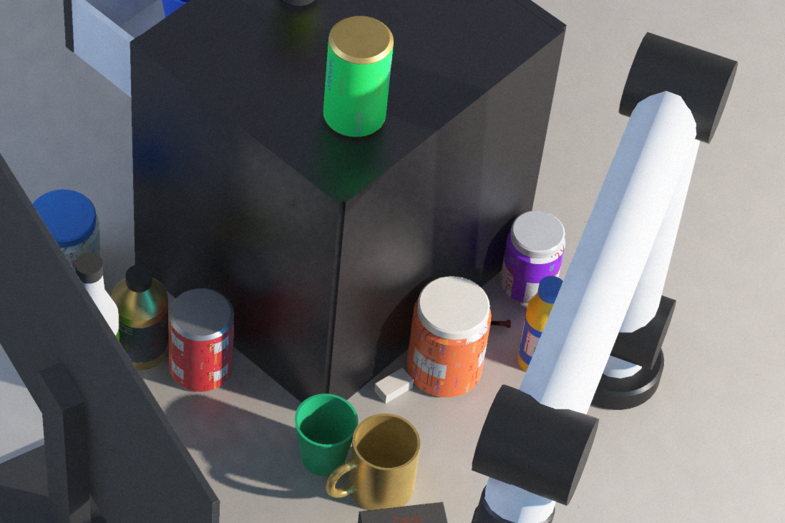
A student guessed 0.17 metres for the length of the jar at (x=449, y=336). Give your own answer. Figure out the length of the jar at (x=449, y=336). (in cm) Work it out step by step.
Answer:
Distance ~ 278.9 cm
Opposite edges: (441, 397), (457, 277)
Size in pixels = sqrt((457 - 441)**2 + (397 - 277)**2) = 121 px
Focal length ~ 2430 px
True size = distance * size in pixels / focal length = 278.9 * 121 / 2430 = 13.9 cm
